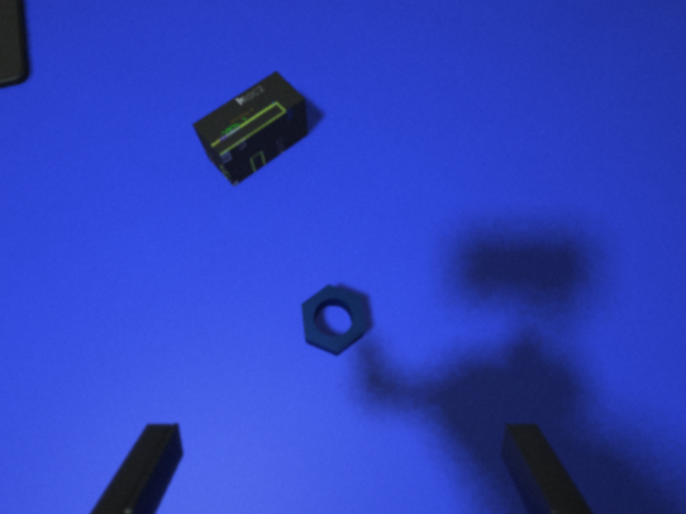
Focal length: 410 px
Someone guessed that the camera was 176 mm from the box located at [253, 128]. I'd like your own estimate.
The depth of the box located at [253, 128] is 281 mm.
